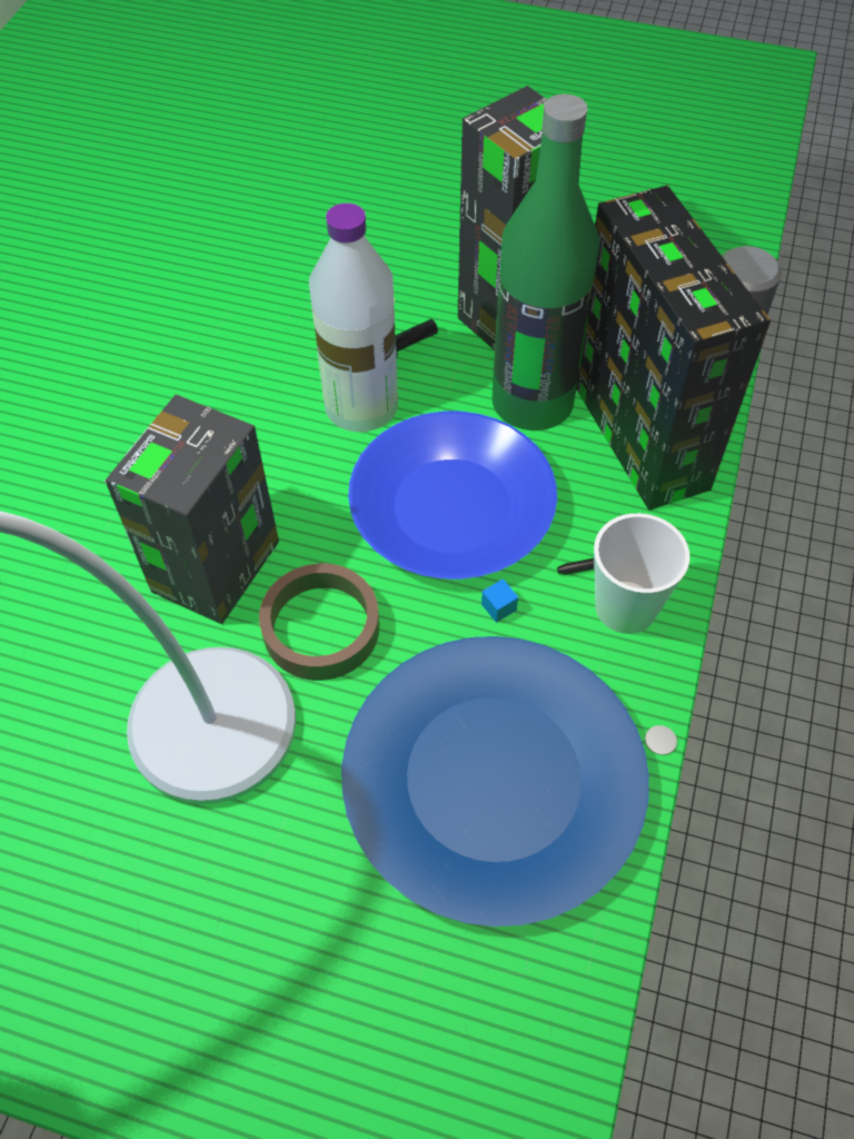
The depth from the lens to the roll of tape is 897 mm.
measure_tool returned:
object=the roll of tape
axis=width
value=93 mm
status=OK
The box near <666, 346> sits 821 mm from the camera.
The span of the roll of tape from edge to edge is 93 mm.
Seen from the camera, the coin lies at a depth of 831 mm.
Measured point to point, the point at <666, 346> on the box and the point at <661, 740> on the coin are 294 mm apart.
